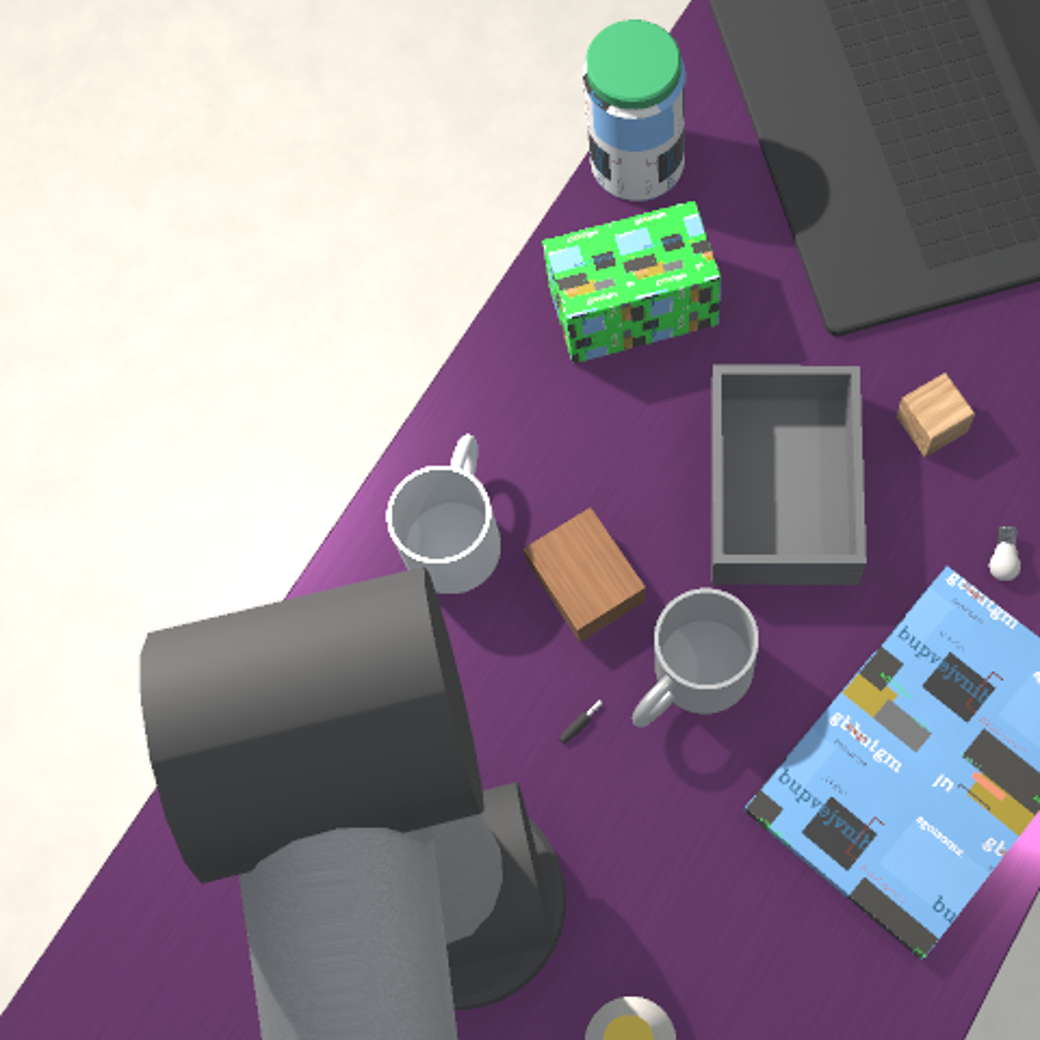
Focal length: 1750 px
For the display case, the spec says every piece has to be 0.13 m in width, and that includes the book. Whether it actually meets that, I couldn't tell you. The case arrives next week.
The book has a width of 0.16 m.
